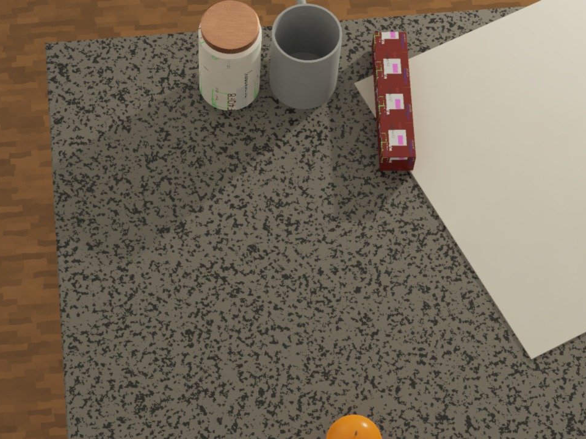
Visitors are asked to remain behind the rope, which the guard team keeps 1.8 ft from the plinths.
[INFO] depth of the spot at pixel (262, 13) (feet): 10.3
